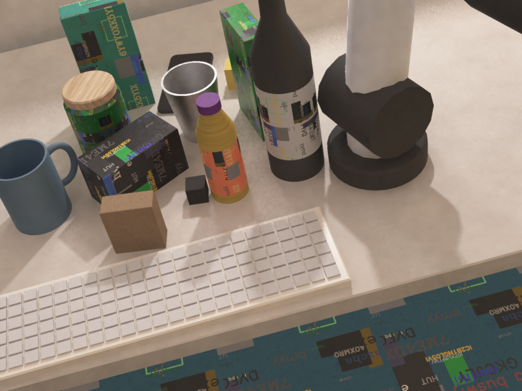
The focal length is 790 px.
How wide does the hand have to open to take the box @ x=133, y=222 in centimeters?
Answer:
Somewhere near 7 centimetres.
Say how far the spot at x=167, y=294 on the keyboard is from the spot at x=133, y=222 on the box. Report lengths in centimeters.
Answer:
It's about 11 centimetres.
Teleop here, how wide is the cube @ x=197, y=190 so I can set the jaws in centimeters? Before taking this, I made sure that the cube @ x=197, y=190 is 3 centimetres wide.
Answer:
3 centimetres wide.
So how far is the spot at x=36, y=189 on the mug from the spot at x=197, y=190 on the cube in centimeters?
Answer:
20 centimetres
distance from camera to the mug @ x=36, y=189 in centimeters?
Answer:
100 centimetres.
